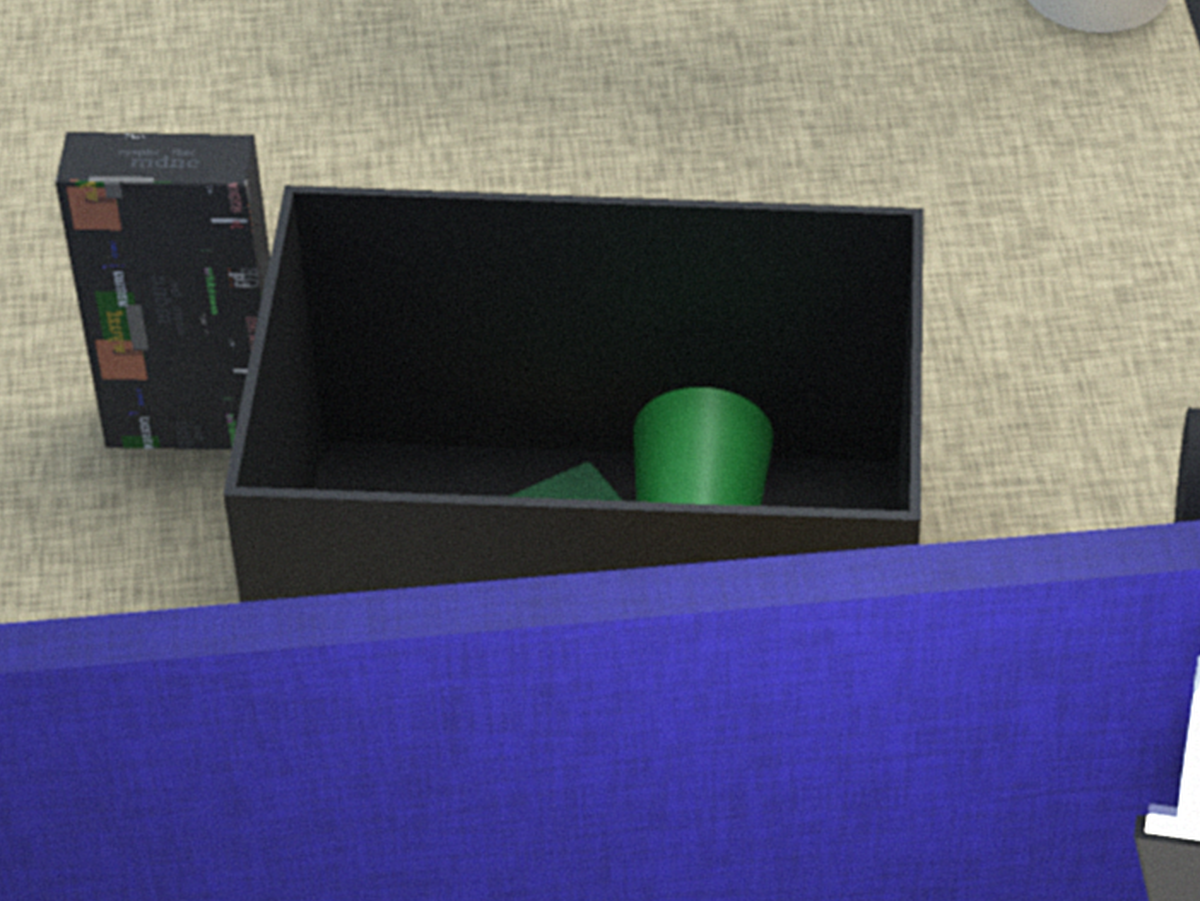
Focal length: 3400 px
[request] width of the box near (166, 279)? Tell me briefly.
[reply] 9 cm
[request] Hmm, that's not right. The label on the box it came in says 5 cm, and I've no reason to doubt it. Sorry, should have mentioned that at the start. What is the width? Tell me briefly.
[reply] 5 cm
